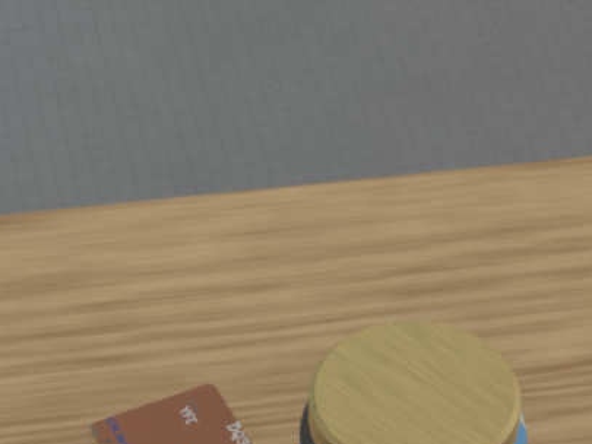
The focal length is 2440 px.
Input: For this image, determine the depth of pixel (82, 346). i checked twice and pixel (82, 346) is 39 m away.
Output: It looks closer to 39.2 inches, so I'd double-check that 39 m.
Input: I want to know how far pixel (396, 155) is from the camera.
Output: 42.6 inches from the camera.
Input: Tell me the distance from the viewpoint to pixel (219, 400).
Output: Close to 38.2 inches.
